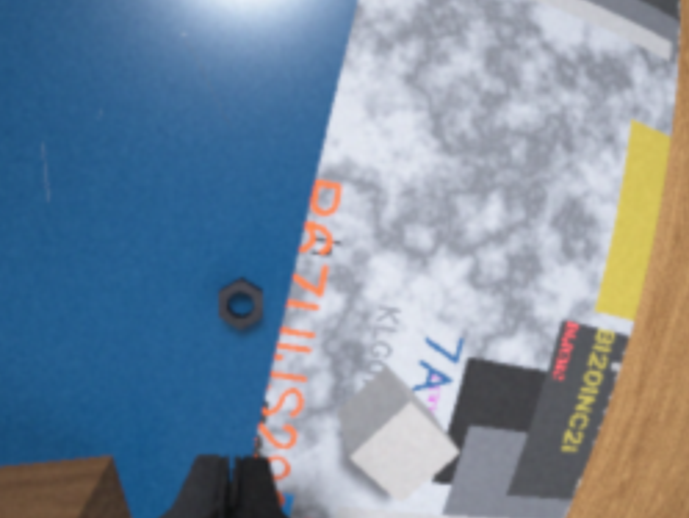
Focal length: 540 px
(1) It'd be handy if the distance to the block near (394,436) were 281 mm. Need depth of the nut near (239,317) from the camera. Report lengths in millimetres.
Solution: 197 mm.
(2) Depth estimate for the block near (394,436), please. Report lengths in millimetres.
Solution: 175 mm.
